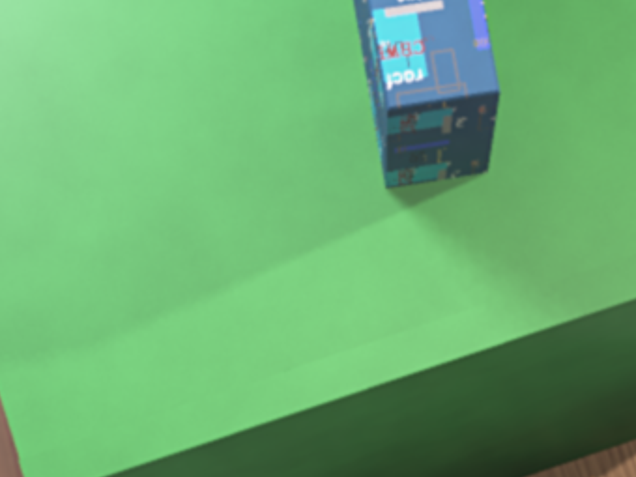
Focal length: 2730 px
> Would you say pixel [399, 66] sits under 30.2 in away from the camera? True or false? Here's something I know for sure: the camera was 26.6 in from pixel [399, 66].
true
